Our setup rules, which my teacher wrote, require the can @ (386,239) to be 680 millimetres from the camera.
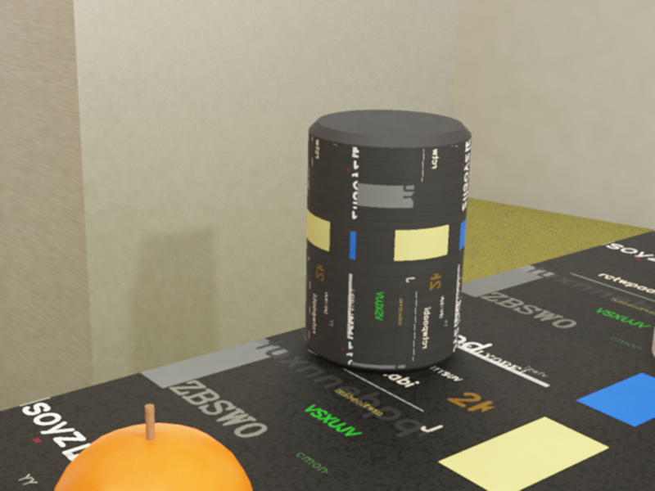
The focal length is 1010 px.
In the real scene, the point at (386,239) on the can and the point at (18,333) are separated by 937 millimetres, point to point.
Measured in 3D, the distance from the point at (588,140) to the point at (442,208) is 2615 millimetres.
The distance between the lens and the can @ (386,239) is 434 millimetres.
